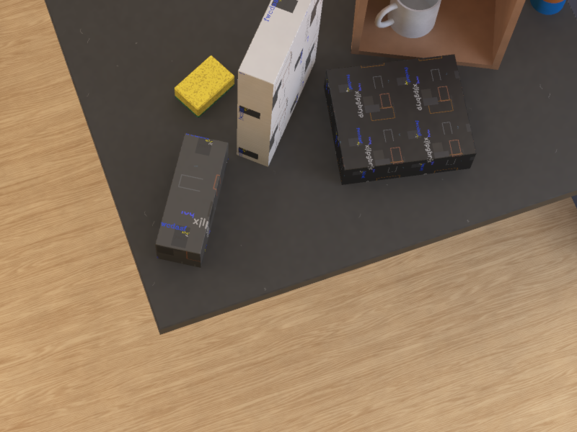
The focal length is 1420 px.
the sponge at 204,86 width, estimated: 0.06 metres
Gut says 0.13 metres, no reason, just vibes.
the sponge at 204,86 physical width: 0.06 metres
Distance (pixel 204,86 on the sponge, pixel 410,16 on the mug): 0.35 metres
